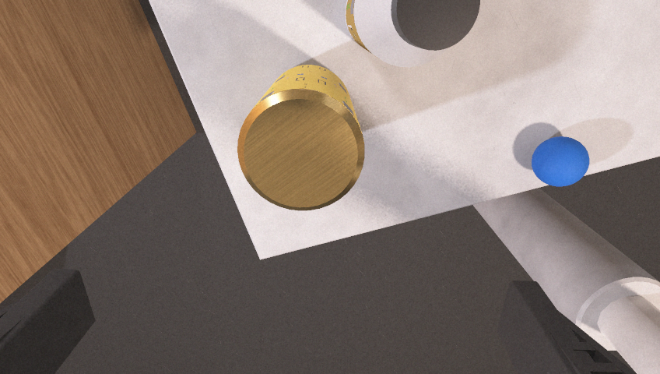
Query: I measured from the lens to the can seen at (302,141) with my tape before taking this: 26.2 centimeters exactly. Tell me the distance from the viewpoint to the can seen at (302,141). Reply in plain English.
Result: The depth is 26.2 centimeters.
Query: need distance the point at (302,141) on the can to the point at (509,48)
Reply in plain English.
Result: Straight line: 26.7 centimeters.
